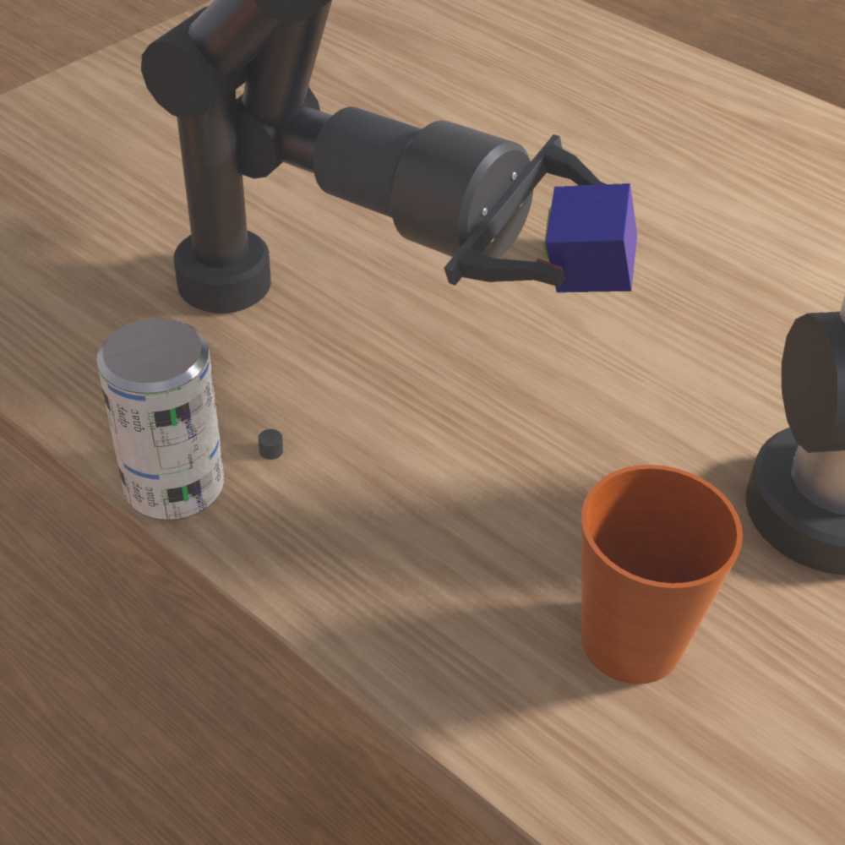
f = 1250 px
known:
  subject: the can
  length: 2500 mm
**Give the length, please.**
About 132 mm, going by the photo. Is 2500 mm a typo?

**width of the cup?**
Close to 80 mm.

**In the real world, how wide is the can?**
Somewhere near 64 mm.

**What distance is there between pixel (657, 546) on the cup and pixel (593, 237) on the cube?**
Roughly 187 mm in a straight line.

